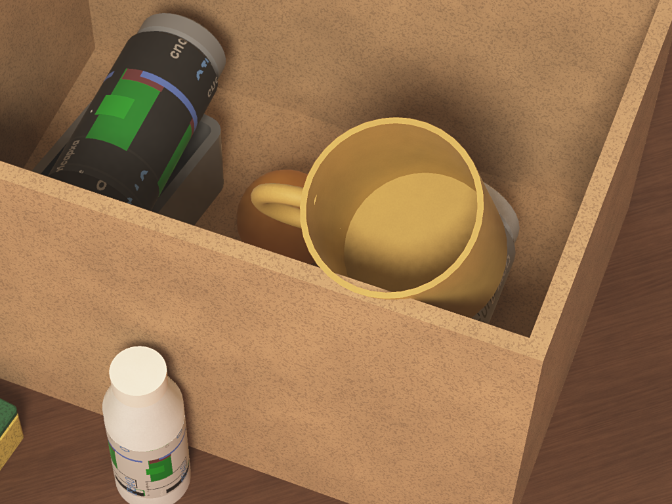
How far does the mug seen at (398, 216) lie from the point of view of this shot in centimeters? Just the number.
98.4
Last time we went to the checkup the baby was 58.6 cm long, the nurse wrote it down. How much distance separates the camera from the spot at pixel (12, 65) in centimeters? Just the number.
111.8
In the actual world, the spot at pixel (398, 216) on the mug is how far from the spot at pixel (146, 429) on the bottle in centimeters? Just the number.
17.5
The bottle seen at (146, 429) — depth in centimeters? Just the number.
98.6
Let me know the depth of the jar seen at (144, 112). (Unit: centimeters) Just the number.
107
